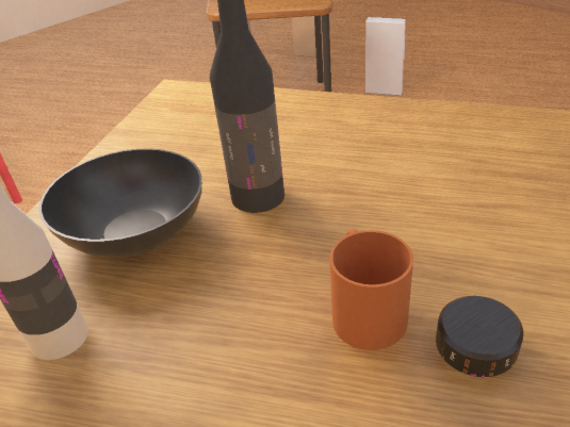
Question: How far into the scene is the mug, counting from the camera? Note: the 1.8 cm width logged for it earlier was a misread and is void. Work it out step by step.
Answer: Physical span ~ 7.7 cm
Edges: (332, 288), (409, 292)
Span in pixels = sqrt((409 - 332)**2 + (292 - 288)**2) = 77 px
Focal length ~ 560 px
Depth = focal length * physical span / span in pixels = 560 * 7.7 / 77 = 56.0 cm
